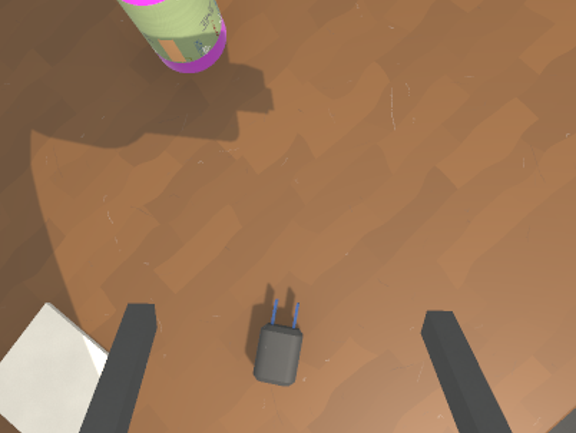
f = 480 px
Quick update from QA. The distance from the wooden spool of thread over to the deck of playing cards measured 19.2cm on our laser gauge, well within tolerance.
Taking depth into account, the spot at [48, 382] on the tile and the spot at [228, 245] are 14.2cm apart.
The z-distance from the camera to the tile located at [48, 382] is 28.9cm.
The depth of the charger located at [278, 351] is 26.7cm.
